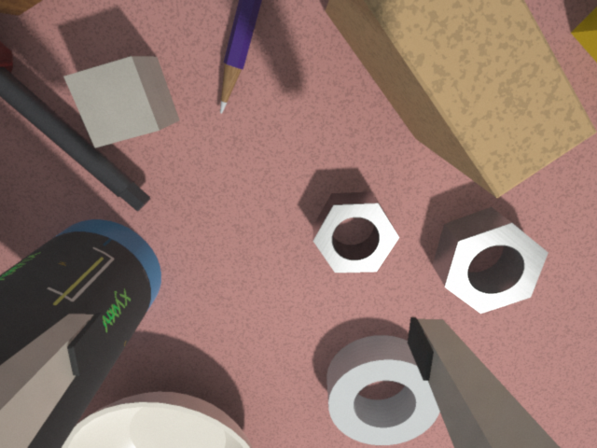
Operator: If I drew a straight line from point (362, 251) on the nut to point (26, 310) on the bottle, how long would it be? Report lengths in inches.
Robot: 5.2
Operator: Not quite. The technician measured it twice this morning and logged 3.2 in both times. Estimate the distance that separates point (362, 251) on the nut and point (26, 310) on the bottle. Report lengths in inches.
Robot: 3.2
